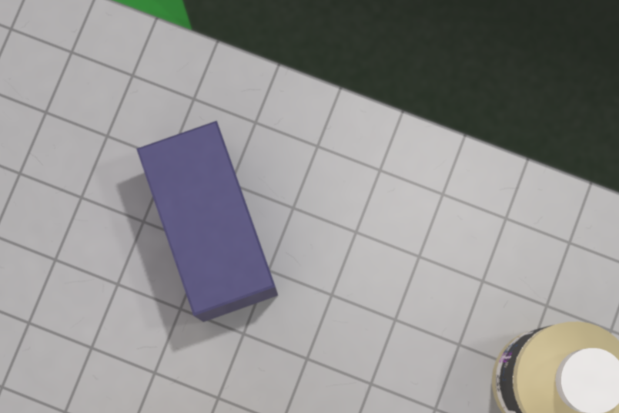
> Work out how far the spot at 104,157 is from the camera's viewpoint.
70.9 cm
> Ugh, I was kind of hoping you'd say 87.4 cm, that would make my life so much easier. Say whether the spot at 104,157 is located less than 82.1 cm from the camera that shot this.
yes
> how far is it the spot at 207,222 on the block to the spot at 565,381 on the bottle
19.7 cm
